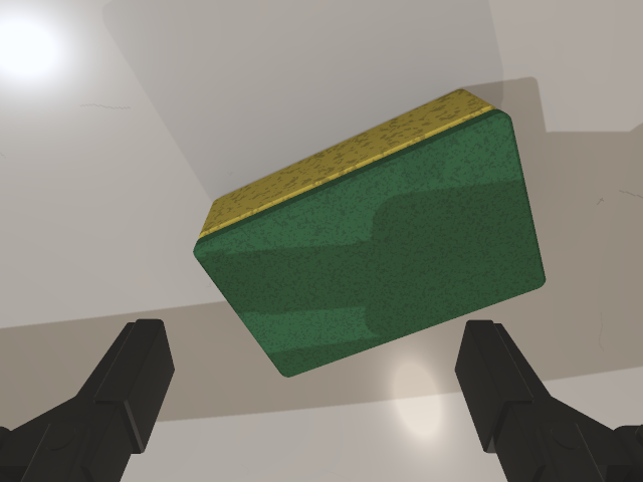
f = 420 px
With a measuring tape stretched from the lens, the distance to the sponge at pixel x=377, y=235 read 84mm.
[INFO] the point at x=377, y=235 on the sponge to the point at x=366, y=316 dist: 21mm
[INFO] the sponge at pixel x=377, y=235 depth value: 84mm
